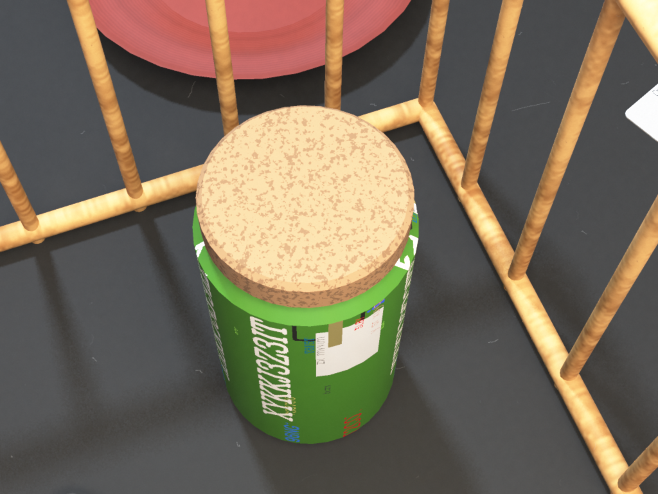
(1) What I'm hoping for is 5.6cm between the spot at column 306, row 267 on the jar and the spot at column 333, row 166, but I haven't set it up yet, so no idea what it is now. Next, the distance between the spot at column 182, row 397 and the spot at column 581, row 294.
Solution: ~18.4cm
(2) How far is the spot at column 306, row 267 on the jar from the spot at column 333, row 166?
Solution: ~3.7cm
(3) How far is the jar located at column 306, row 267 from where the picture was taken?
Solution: ~30.1cm
